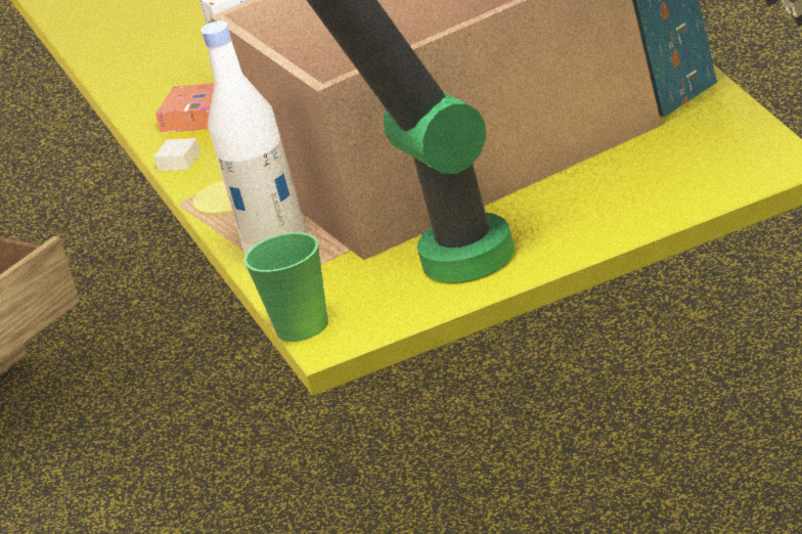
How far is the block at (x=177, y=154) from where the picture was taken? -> Approximately 5.02 m
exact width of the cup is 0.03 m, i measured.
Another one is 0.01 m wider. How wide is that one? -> 0.04 m
